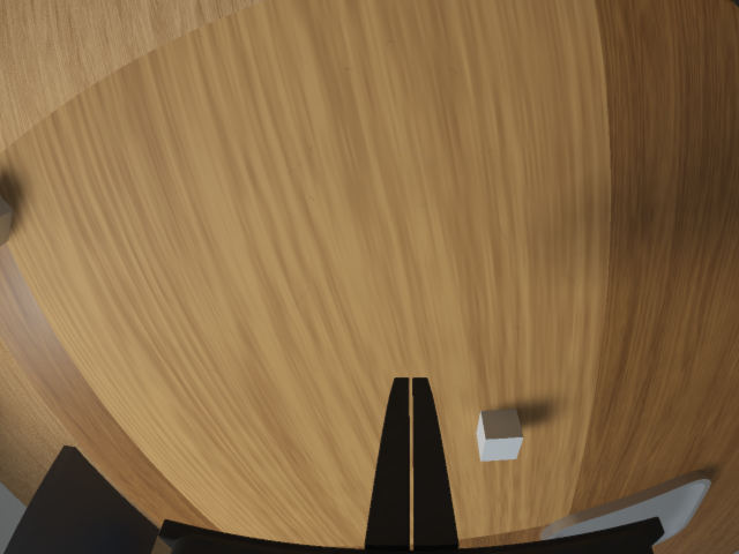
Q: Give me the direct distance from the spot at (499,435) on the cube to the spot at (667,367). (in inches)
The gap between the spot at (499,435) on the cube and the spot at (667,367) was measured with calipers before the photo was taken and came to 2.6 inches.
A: 2.6 inches
